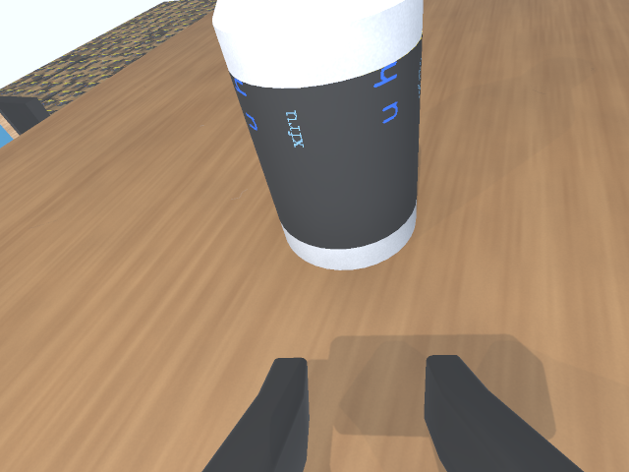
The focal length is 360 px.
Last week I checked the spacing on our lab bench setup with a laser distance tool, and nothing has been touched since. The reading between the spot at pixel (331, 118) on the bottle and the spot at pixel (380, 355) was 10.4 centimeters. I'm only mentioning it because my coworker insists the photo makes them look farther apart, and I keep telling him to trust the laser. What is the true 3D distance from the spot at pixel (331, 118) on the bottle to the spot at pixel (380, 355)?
10.4 centimeters

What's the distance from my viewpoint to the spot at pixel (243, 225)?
24 centimeters

